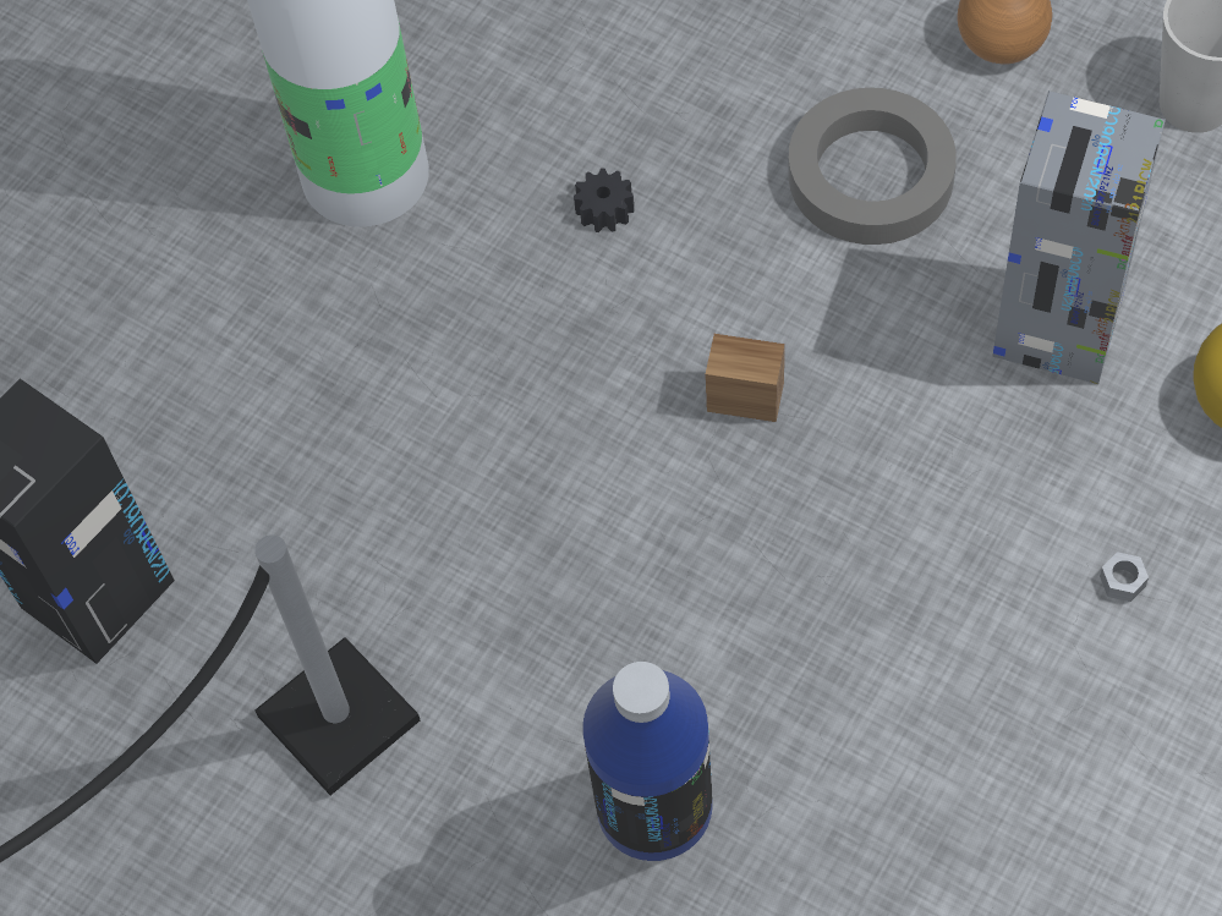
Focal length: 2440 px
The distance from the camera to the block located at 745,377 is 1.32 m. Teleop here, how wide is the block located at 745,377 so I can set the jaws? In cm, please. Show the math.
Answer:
Distance from the camera ≈ 132.0 cm (your figure)
Edges: (705, 371), (783, 383)
Size in the image = √((783 − 705)² + (383 − 371)²) = 79 px
Physical size = distance from the camera × size in the image / focal length = 132.0 × 79 / 2440 = 4.3 cm
